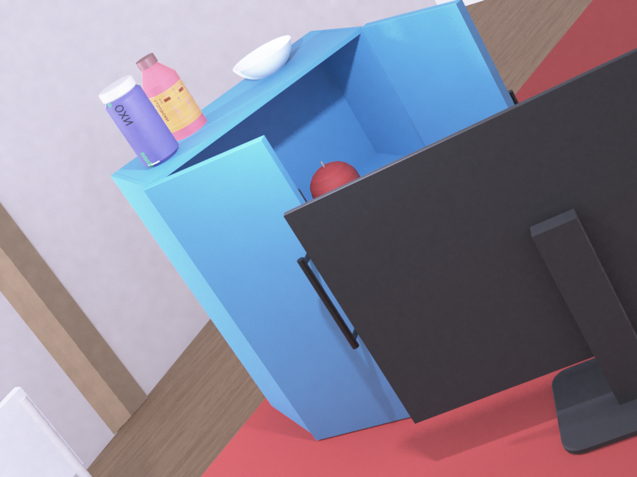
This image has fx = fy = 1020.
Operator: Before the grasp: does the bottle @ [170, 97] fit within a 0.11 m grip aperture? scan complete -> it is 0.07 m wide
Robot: Yes.
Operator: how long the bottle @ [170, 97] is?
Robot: About 0.17 m.
